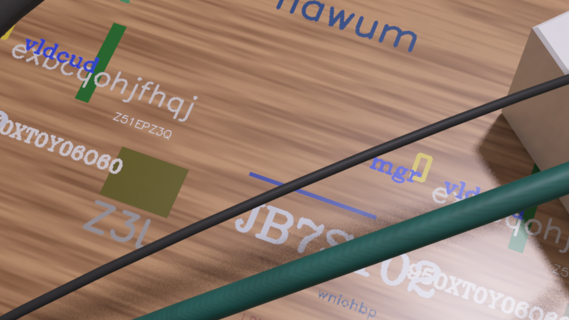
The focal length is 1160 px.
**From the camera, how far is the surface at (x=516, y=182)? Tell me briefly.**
38.6 centimeters from the camera.

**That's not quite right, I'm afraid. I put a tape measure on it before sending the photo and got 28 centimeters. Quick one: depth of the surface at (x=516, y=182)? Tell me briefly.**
The depth is 28 centimeters.

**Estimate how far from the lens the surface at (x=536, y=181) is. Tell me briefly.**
27.9 centimeters.

